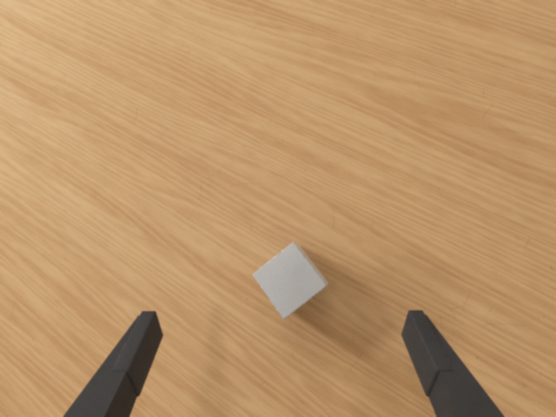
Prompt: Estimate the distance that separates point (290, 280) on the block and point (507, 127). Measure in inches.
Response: 6.5 in.

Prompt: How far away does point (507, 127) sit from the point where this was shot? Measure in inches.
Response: 7.3 in.

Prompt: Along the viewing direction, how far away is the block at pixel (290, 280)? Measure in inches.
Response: 6.4 in.

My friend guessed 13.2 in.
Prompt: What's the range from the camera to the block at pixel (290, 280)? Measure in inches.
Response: 6.4 in.

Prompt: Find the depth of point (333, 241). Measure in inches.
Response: 7.6 in.

